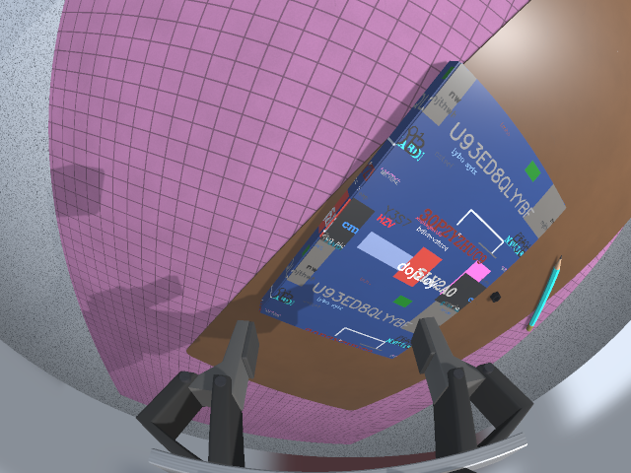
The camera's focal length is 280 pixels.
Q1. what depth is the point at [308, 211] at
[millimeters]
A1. 176 millimeters

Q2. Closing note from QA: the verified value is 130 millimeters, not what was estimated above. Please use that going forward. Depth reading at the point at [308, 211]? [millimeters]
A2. 130 millimeters

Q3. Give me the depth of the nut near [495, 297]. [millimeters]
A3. 163 millimeters

